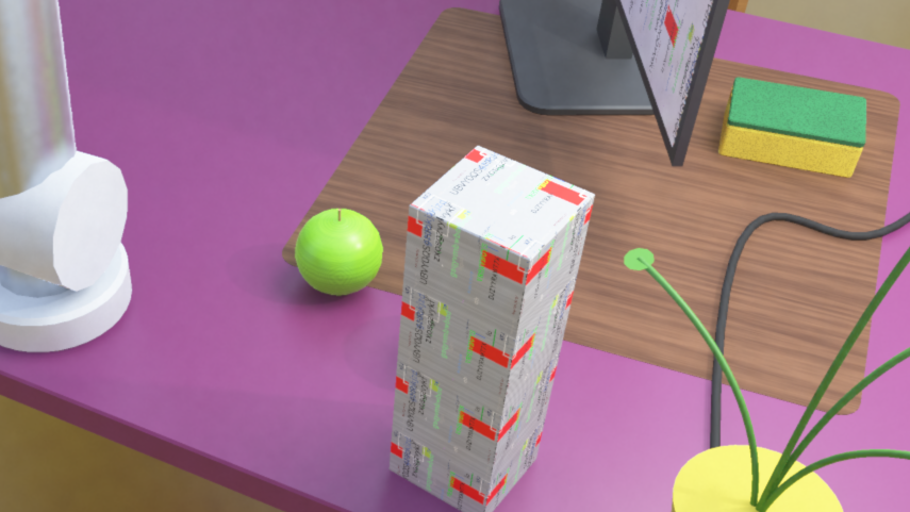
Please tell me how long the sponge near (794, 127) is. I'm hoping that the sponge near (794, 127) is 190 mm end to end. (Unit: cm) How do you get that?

Distance ≈ 98.5 cm
Opposite edges: (725, 114), (865, 139)
Size in pixels = √((865 - 725)² + (139 - 114)²) = 142 px
Focal length ≈ 1150 px
Physical size = distance · size in pixels / focal length = 98.5 · 142 / 1150 = 12.2 cm
